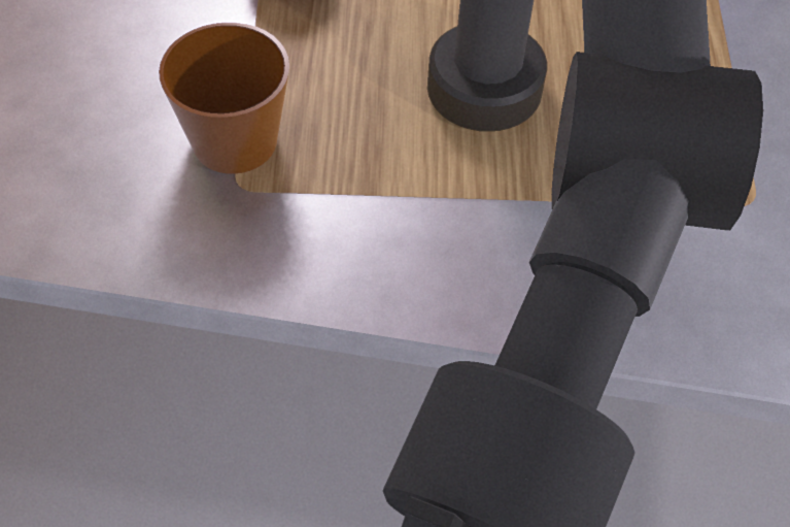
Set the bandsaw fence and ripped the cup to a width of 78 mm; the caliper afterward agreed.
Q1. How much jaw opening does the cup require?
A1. 78 mm.

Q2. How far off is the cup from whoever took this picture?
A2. 732 mm.

